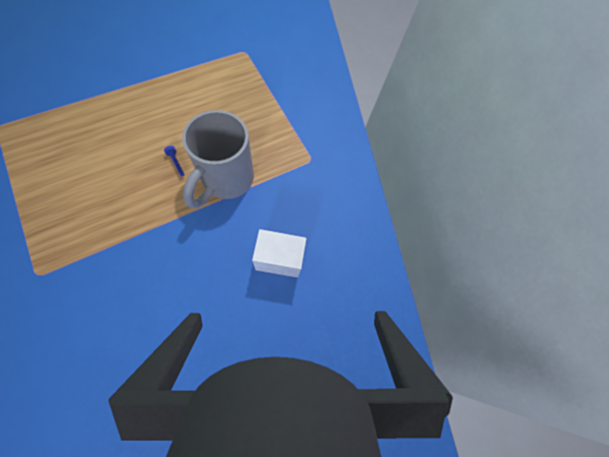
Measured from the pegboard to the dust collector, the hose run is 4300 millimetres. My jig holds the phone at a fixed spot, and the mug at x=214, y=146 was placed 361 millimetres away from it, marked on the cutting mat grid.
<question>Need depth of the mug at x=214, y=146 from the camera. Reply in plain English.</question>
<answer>361 millimetres.</answer>
